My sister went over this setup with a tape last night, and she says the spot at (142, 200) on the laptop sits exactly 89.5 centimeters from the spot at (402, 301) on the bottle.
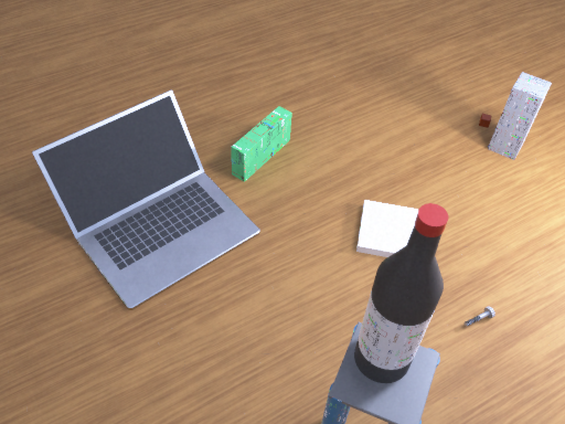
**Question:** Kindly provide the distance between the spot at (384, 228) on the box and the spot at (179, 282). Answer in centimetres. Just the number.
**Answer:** 47.9

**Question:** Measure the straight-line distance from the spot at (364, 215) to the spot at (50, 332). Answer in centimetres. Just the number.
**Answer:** 72.8

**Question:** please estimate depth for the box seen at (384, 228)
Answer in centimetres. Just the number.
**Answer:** 145.1

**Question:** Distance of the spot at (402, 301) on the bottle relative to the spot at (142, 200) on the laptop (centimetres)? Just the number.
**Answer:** 89.5

